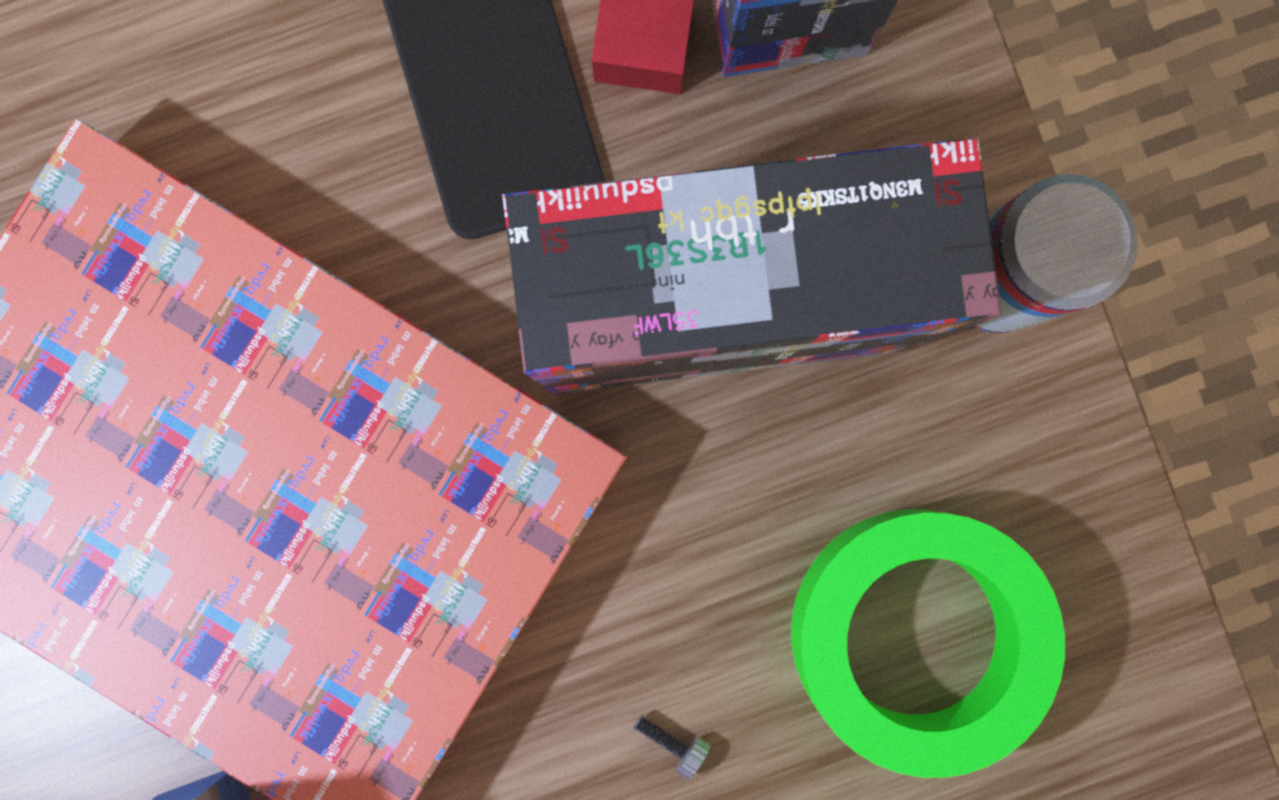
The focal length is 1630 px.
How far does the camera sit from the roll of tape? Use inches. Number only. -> 28.5
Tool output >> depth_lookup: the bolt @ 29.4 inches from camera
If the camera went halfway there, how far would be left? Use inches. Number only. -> 14.7
